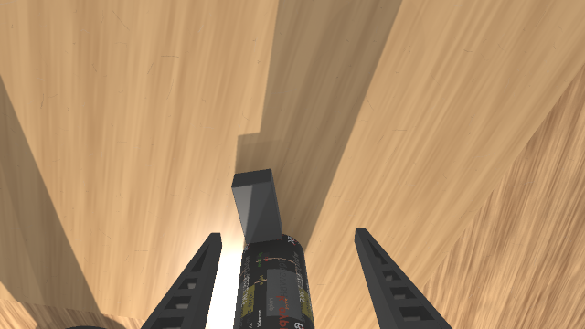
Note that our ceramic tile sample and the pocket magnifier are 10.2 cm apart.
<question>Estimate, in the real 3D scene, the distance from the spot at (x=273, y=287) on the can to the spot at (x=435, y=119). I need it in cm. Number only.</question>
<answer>16.1</answer>
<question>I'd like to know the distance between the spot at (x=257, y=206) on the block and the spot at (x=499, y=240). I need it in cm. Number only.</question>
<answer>22.5</answer>
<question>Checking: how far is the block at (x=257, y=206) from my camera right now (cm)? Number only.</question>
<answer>20.5</answer>
